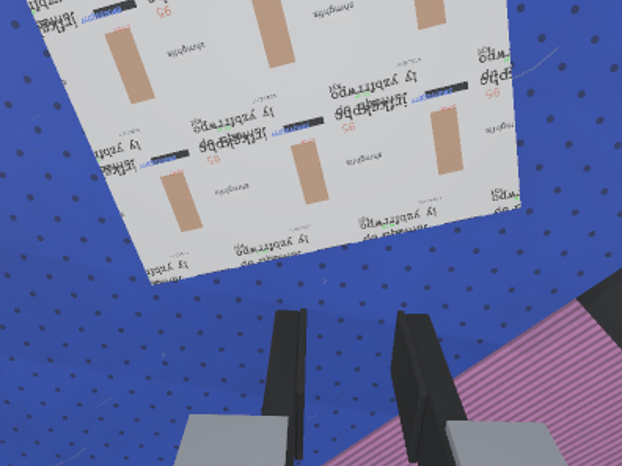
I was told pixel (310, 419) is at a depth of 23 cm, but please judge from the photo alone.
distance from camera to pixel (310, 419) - 32 cm
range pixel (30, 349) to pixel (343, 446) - 21 cm
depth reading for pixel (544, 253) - 27 cm
